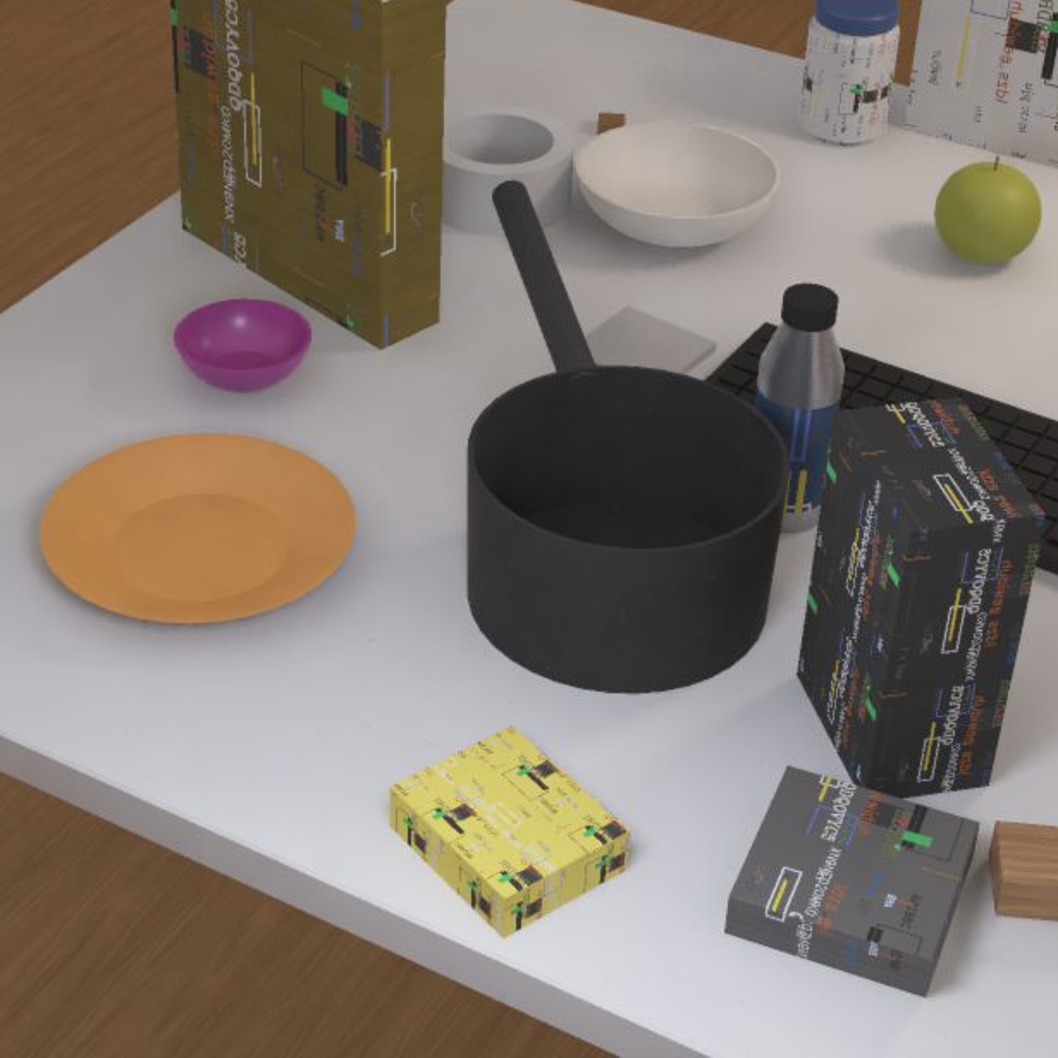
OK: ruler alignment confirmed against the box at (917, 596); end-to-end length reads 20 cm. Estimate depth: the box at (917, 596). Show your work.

Physical span ≈ 20.0 cm, as given
Opposite edges: (892, 795), (948, 399)
Apparent span = √((948 − 892)² + (795 − 399)²) = 400 px
Focal length ≈ 2290 px
Depth = focal length × physical span ÷ apparent span = 2290 × 20.0 ÷ 400 = 114.5 cm
